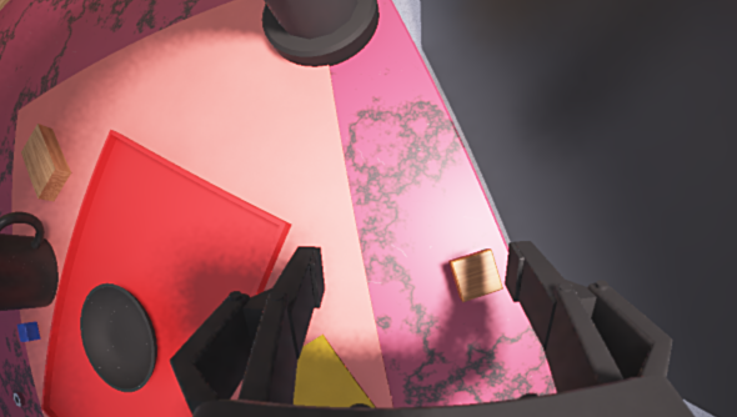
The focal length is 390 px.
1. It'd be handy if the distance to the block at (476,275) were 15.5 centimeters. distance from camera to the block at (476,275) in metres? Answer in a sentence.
The distance from the camera to the block at (476,275) is 0.22 m.
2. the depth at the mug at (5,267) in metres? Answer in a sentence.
The z-distance from the camera to the mug at (5,267) is 0.23 m.
